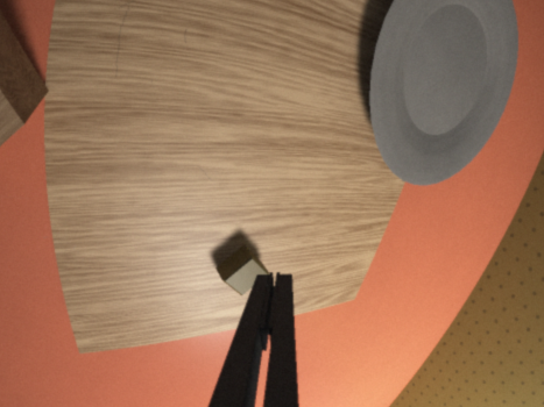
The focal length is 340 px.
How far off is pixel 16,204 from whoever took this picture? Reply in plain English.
Pixel 16,204 has a depth from the camera of 14.8 cm.
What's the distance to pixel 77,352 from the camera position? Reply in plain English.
The camera is separated from pixel 77,352 by 21.2 cm.
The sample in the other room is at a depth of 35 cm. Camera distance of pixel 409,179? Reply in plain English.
Pixel 409,179 sits 26 cm from the camera.
